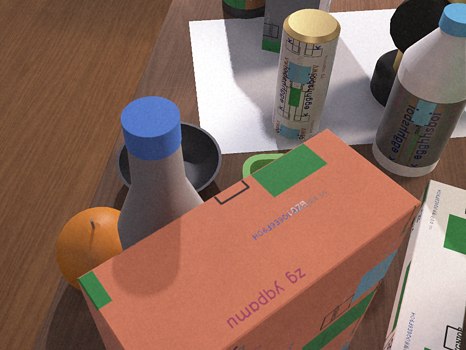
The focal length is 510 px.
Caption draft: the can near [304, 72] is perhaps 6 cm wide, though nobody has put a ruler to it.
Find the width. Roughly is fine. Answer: 5 cm
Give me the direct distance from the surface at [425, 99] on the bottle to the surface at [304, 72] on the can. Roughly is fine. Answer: 11 cm
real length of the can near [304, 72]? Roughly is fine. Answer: 14 cm
